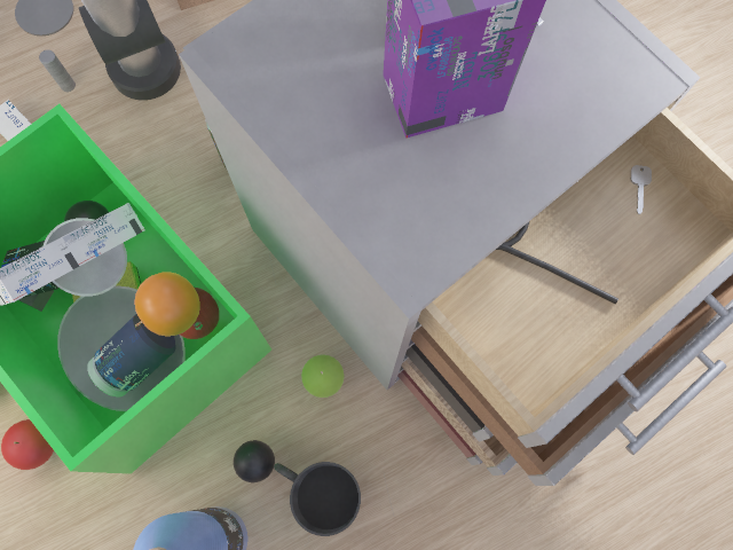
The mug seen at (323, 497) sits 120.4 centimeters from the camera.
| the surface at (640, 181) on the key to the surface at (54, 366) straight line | 100.3 centimeters. |
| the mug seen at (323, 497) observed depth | 120.4 centimeters. |
